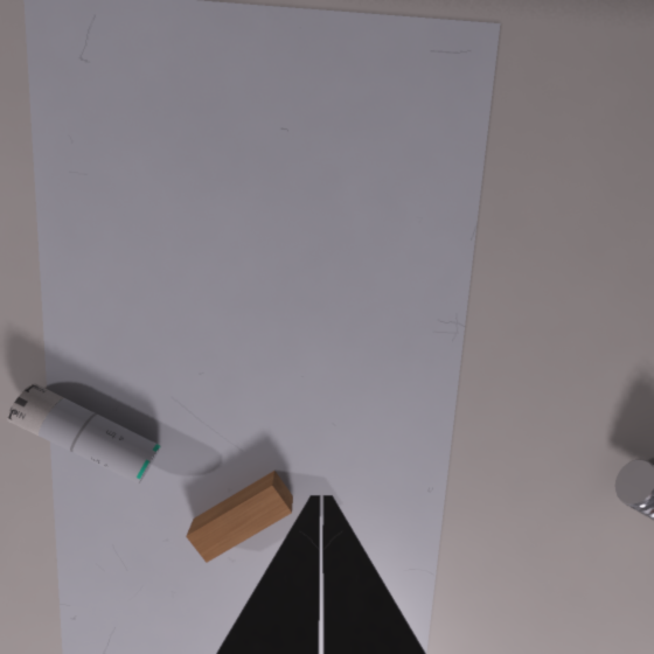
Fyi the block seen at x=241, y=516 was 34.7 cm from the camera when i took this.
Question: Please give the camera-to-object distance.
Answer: 34.7 cm

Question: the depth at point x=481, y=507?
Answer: 37.6 cm

